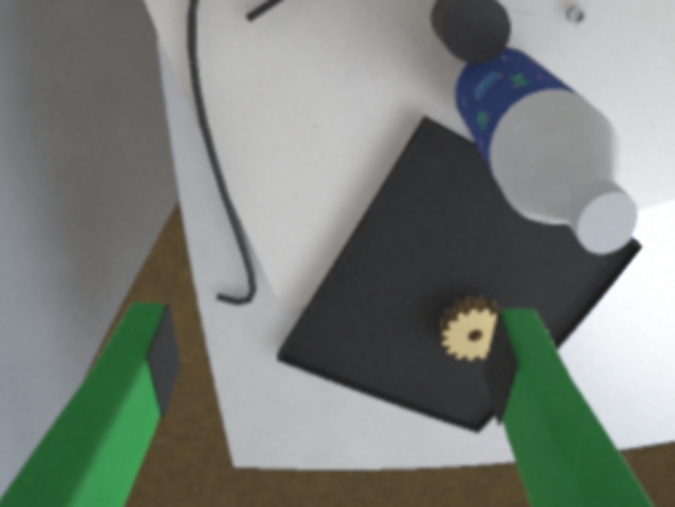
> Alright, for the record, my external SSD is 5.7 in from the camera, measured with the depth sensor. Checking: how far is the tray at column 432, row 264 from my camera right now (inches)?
The depth is 19.3 in.
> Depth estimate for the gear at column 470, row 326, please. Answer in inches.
19.6 in from the camera.
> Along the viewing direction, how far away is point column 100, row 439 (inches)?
It's about 3.3 in away.
